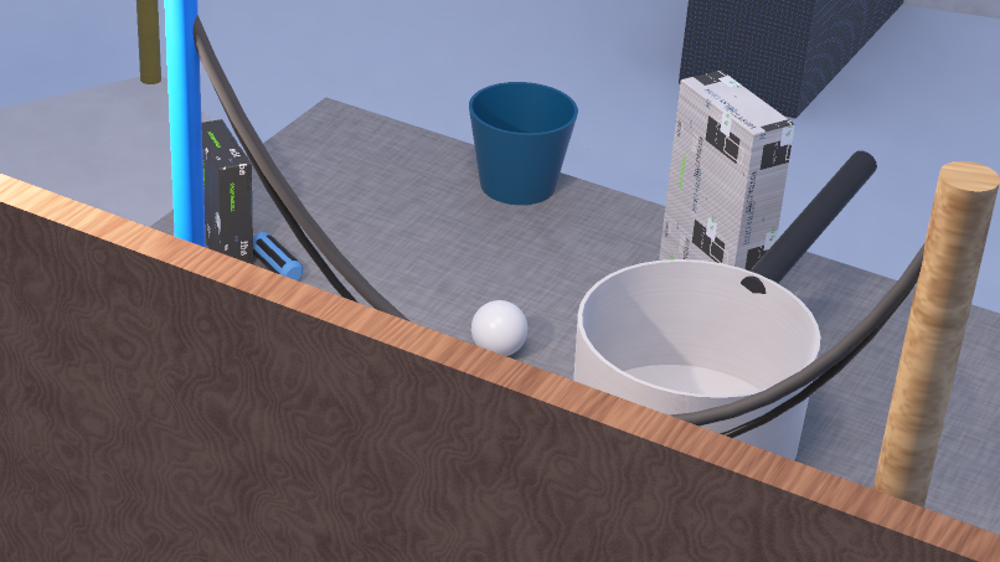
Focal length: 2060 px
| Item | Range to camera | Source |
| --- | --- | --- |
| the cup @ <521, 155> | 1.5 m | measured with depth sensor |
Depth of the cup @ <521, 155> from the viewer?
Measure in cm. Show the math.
Depth = 150.0 cm (as stated)
So the depth is 150.0 cm.
